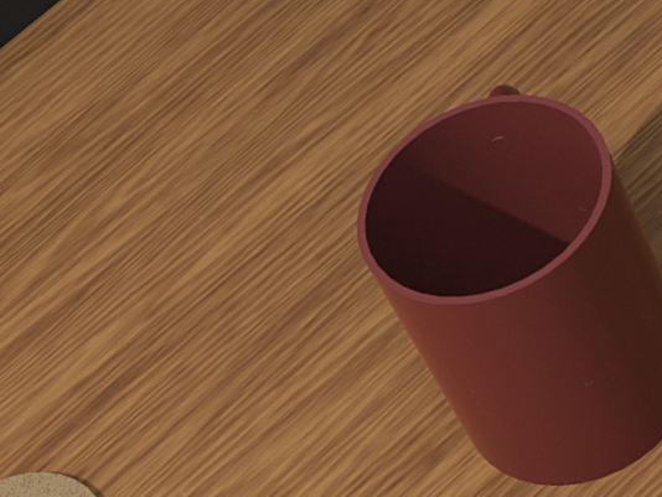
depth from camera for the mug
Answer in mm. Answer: around 700 millimeters
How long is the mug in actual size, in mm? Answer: around 143 millimeters
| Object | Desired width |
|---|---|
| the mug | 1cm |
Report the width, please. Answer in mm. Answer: around 87 millimeters
